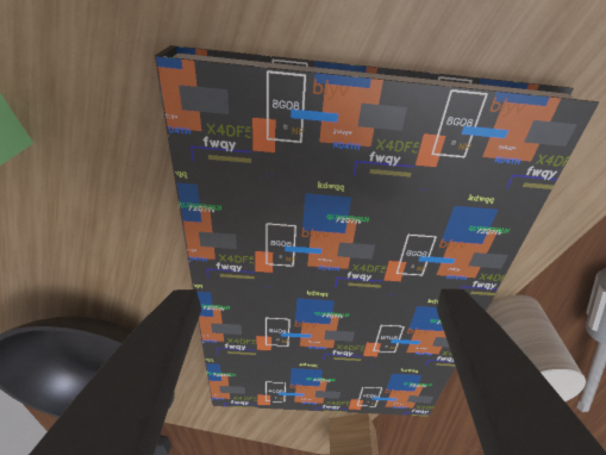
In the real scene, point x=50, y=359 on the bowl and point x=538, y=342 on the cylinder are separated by 270 mm, point to point.
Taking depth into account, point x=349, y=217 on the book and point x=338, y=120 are 40 mm apart.
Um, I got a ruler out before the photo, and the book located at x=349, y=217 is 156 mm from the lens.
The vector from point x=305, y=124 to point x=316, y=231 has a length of 48 mm.
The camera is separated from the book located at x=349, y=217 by 156 mm.
